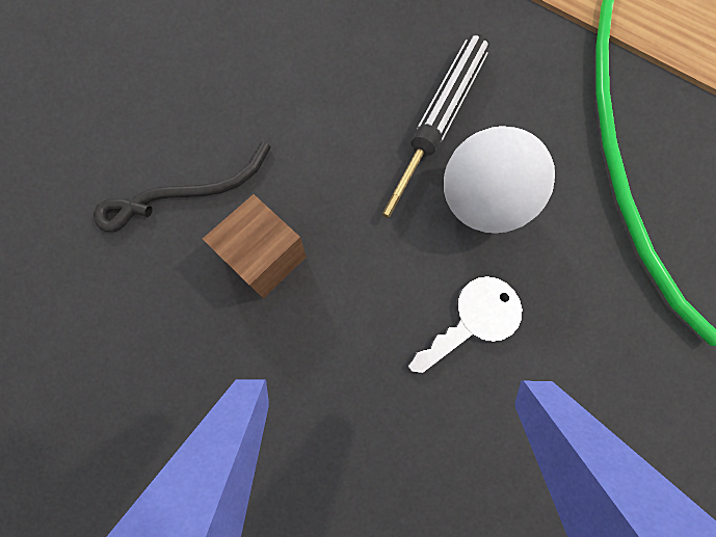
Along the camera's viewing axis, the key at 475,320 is 14.2cm out.
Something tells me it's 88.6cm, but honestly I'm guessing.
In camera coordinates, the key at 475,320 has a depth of 14.2cm.
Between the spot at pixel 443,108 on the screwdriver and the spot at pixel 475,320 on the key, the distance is 9.2cm.
